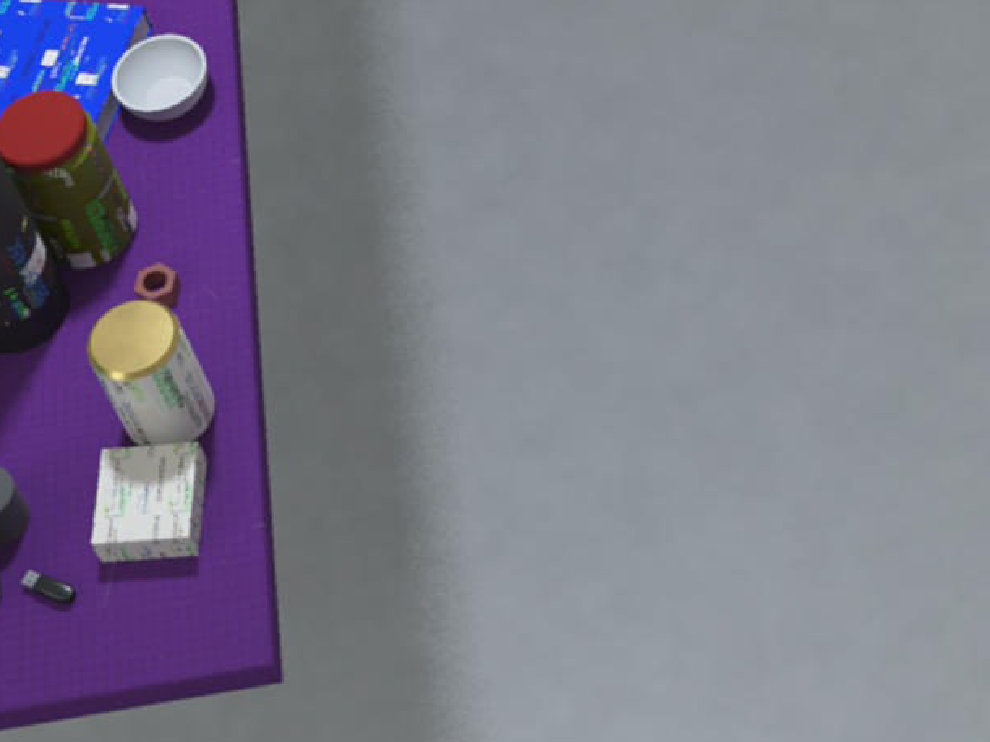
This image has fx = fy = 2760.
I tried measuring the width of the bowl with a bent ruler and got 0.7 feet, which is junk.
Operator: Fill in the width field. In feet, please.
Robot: roughly 0.3 feet
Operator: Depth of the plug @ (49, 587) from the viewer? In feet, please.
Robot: roughly 6.9 feet
